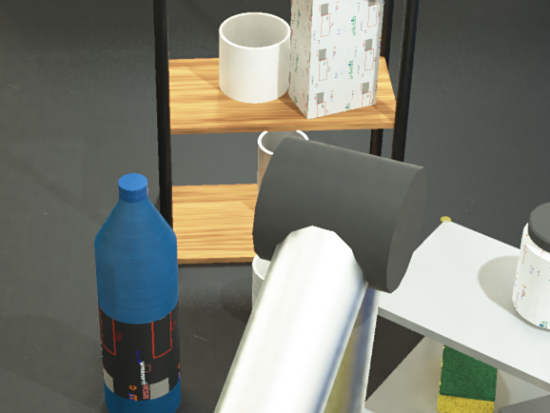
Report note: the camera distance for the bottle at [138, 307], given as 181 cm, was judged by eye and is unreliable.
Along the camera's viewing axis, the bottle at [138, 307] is 154.5 cm out.
